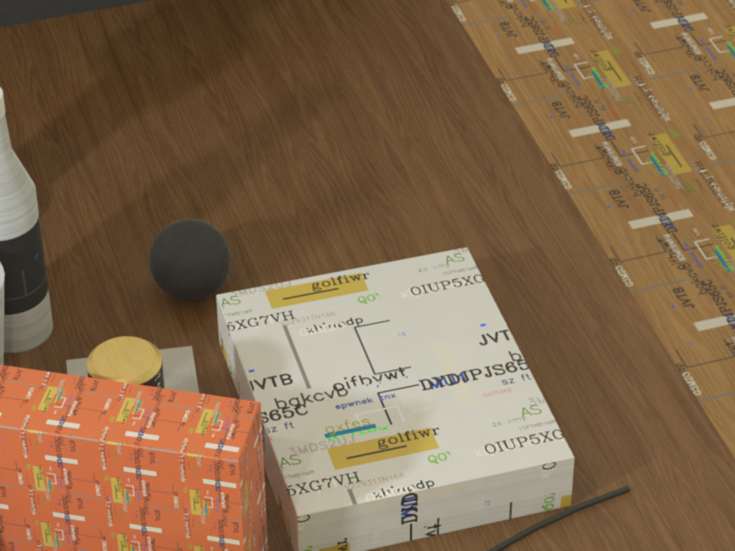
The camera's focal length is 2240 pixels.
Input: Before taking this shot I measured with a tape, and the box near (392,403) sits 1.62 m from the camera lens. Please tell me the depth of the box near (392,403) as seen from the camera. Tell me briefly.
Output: It's 1.62 m.
